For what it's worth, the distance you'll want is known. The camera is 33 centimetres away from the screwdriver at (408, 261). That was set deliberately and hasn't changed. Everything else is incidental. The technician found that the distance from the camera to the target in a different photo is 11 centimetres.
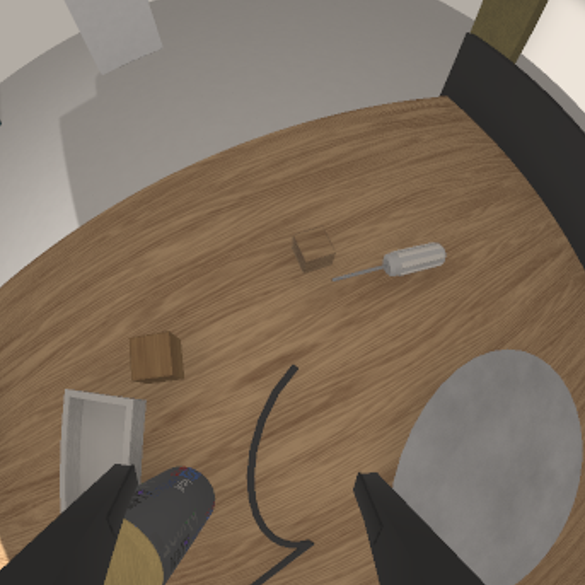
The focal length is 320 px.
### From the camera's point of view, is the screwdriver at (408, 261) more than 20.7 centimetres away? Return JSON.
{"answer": true}

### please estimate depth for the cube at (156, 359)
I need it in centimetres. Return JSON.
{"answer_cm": 26.4}

